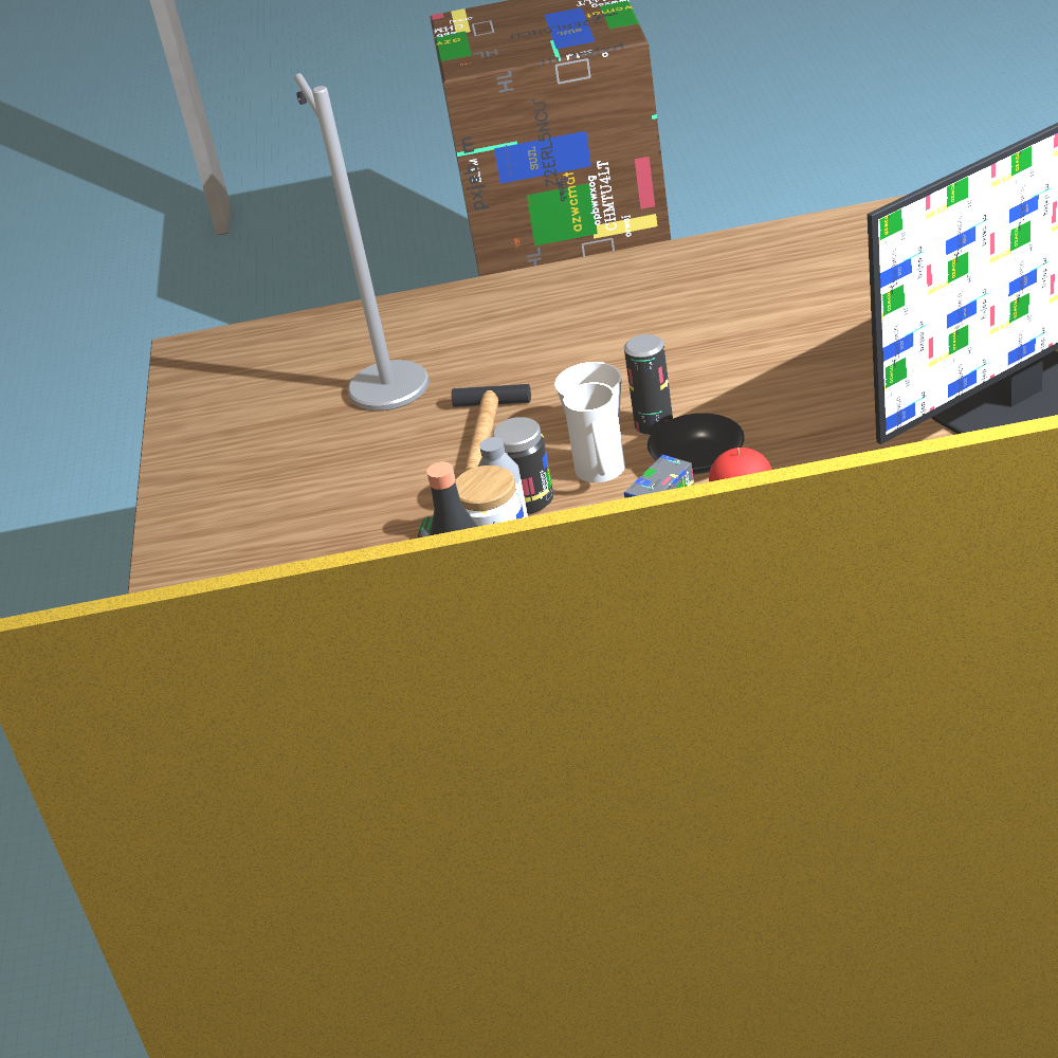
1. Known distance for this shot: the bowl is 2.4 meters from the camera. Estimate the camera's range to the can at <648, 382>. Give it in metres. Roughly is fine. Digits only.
2.4
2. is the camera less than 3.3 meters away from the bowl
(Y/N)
Y.
